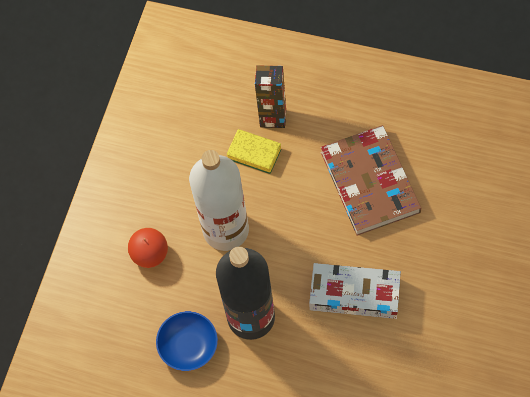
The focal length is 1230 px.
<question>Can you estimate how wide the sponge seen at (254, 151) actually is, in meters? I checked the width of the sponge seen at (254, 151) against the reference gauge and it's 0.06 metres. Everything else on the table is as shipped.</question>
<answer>0.06 metres</answer>
